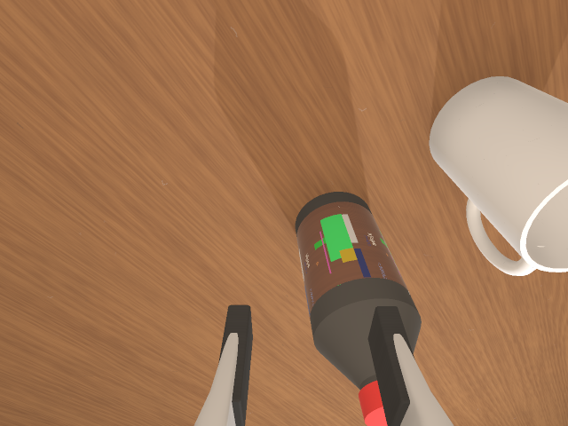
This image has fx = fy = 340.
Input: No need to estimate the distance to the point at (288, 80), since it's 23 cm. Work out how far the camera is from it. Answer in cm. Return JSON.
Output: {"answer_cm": 23}
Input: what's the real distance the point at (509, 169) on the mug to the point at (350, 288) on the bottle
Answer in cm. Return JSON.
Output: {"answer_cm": 11}
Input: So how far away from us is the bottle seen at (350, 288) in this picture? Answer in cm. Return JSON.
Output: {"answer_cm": 20.6}
